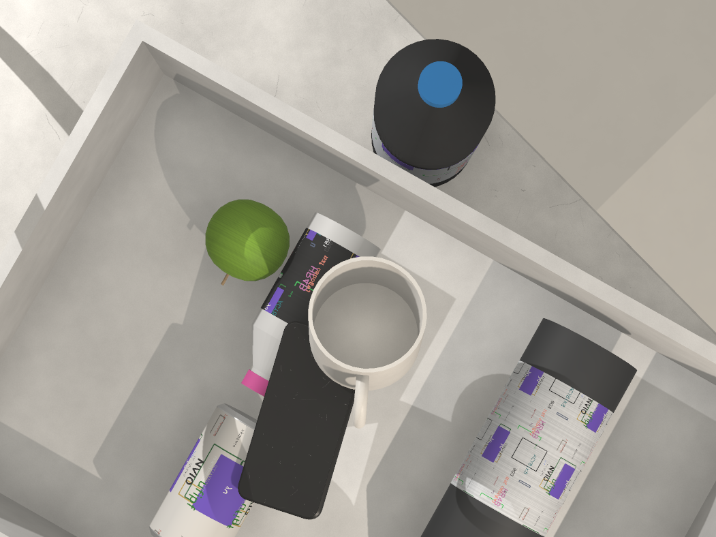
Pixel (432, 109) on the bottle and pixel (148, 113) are 37 cm apart.
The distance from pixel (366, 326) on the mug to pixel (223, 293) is 15 cm.
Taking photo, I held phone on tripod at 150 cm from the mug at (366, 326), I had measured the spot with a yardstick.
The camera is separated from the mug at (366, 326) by 150 cm.
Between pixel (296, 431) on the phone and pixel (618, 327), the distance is 29 cm.
